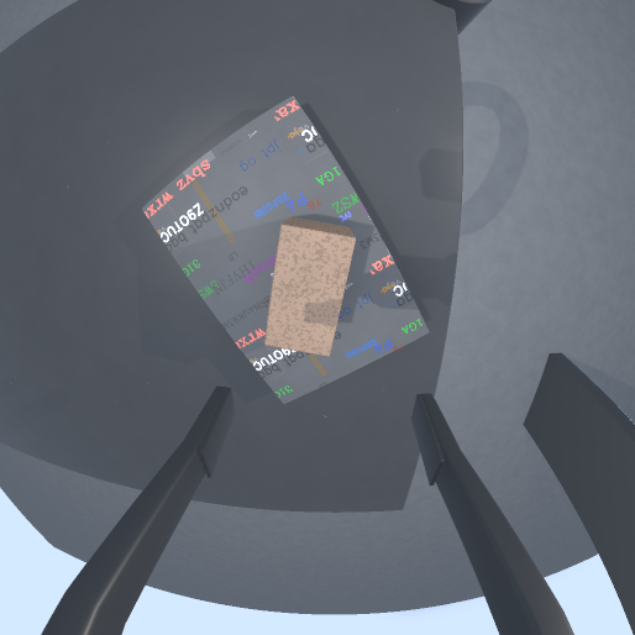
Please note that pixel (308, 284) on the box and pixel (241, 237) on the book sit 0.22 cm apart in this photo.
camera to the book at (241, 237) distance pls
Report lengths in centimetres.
23.8 cm
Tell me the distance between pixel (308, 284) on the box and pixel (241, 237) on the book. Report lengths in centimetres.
It looks closer to 8.4 cm, so I'd double-check that 0.22 cm.
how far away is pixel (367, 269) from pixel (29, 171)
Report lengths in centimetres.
40.5 cm
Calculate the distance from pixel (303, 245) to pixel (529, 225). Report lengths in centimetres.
124.6 cm
